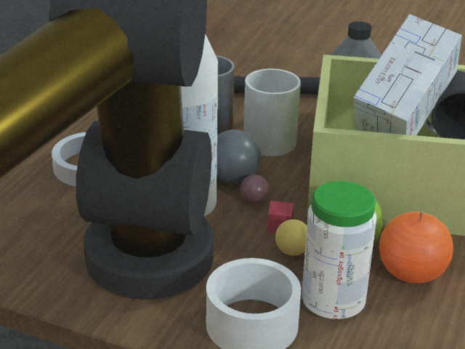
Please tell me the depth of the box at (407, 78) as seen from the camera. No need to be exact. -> 0.99 m
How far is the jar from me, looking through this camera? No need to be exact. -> 0.86 m
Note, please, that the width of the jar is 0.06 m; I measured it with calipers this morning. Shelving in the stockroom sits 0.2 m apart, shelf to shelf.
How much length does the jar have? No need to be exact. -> 0.13 m
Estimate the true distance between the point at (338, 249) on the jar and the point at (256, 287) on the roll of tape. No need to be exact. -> 0.1 m
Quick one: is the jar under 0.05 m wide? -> no
